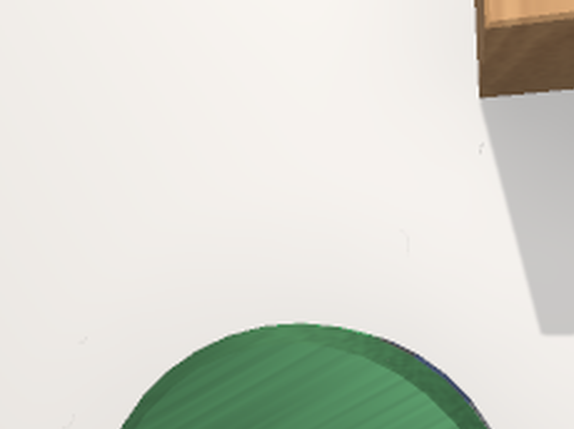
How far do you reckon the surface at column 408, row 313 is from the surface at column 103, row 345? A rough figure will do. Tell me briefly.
It's about 8 cm.
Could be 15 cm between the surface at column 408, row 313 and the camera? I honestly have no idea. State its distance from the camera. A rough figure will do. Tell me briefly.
Maybe 16 cm.
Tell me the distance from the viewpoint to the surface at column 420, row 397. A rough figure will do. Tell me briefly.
About 12 cm.
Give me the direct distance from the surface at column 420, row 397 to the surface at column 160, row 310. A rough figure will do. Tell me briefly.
About 8 cm, straight-line.
